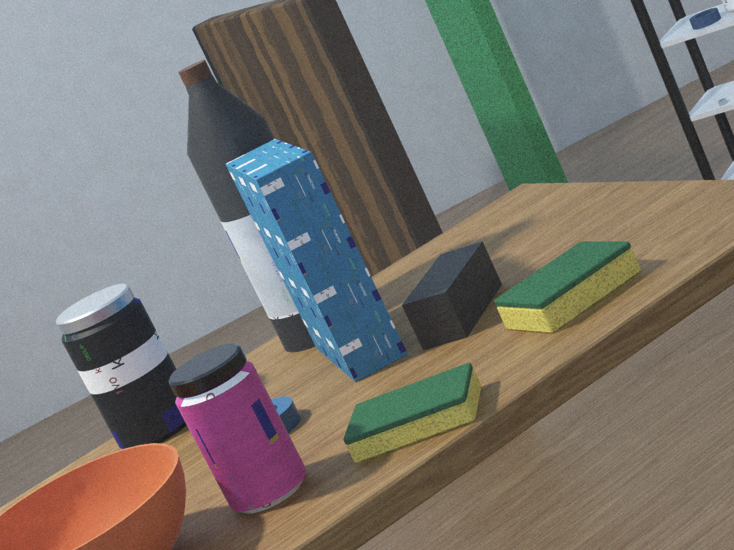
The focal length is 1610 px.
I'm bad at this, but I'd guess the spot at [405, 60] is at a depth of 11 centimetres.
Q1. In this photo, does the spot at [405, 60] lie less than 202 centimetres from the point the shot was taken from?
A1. No.

